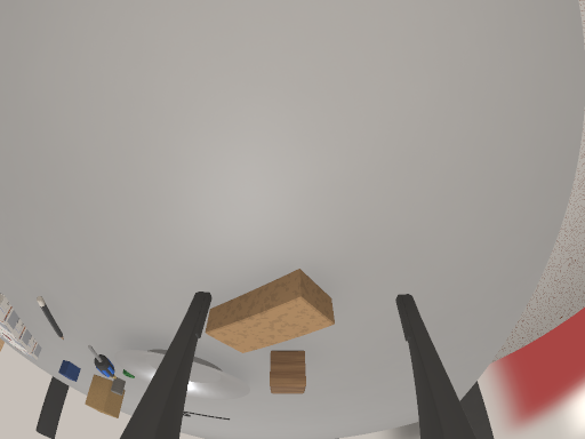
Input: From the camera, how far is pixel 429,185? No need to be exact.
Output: 11 centimeters
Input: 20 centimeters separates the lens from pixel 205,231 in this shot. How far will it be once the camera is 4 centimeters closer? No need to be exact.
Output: 16 centimeters
